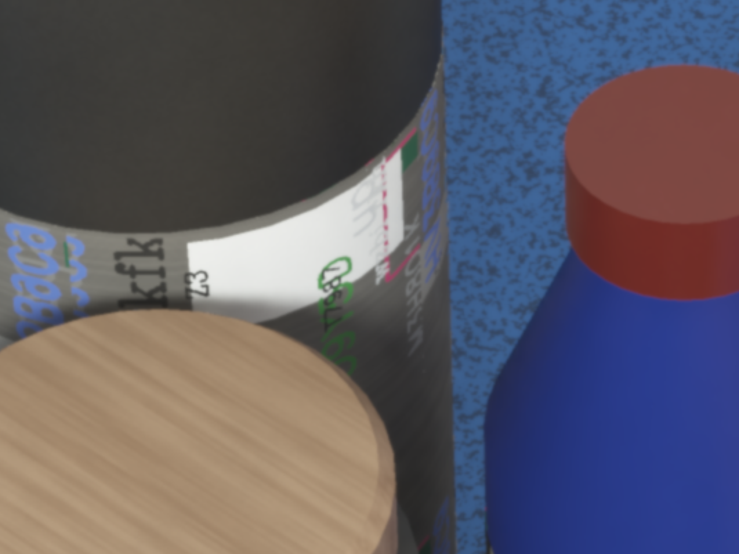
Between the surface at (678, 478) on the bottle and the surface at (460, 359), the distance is 20 centimeters.
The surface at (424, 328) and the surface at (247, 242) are 4.6 centimeters apart.
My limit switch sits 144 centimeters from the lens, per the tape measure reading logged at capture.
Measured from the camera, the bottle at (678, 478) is 63.8 centimeters away.
